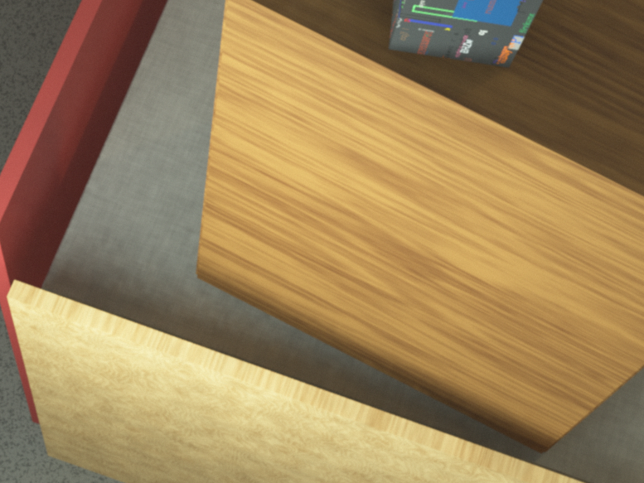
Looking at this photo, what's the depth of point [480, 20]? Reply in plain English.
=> Roughly 105.3 centimetres.
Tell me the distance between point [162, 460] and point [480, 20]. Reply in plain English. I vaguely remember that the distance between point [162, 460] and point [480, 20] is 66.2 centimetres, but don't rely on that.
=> That's roughly 116.4 centimetres.
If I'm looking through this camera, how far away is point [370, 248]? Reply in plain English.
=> The camera is 141.1 centimetres from point [370, 248].
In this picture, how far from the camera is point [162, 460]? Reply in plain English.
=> It's 206.8 centimetres away.
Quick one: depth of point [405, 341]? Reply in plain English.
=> It's roughly 158.5 centimetres from the lens.
